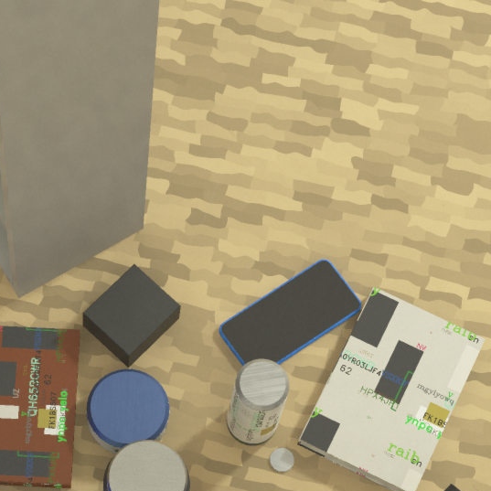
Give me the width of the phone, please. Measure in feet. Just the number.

0.2

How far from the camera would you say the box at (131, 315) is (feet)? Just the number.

6.4

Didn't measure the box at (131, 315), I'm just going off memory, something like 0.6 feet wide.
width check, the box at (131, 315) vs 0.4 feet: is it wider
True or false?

False

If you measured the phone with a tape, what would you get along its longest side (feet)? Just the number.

0.5

